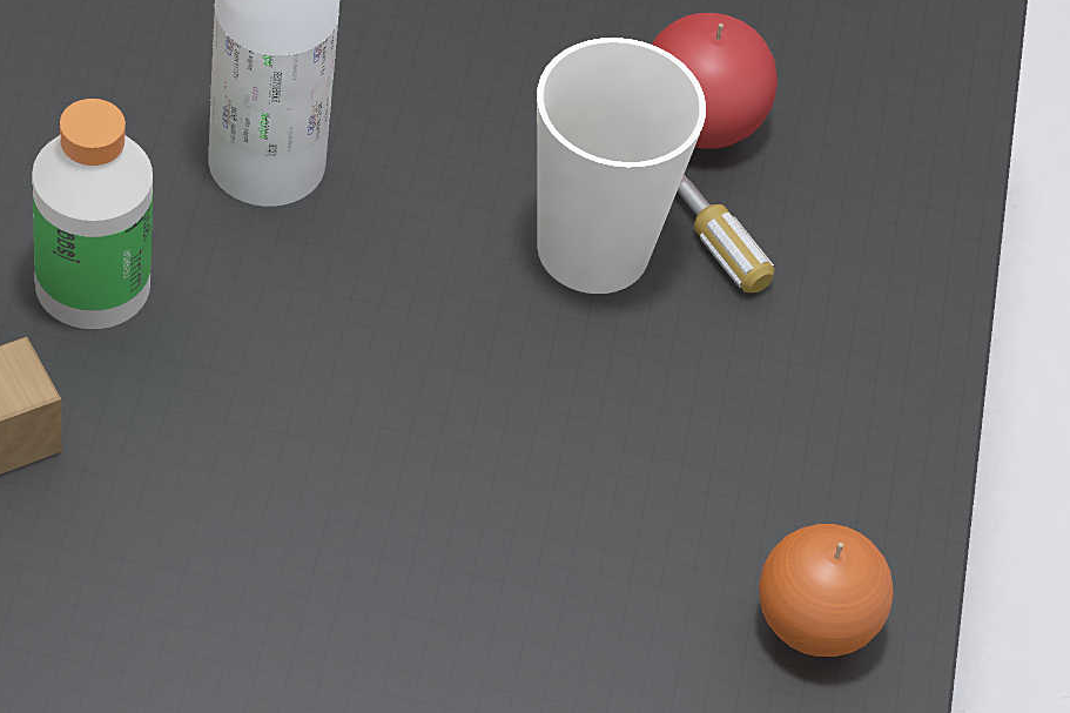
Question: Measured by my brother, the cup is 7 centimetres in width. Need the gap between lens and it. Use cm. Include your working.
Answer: True size = 7.0 cm (given)
Opposite edges: (537, 165), (686, 165)
Size in the image = 686 - 537 = 149 px
Focal length ≈ 3350 px
Distance = focal length × true size / size in the image = 3350 × 7.0 / 149 = 157.4 cm
